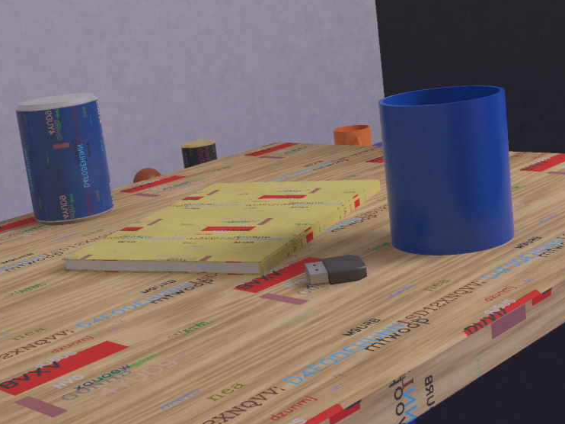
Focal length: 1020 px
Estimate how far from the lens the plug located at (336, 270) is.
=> It's 649 millimeters away.
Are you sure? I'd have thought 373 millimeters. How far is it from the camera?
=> Estimated at 649 millimeters.
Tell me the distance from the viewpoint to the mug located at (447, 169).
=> Roughly 672 millimeters.
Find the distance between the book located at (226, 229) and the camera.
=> 789 millimeters.
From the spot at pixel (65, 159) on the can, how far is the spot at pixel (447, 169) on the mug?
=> Around 378 millimeters.
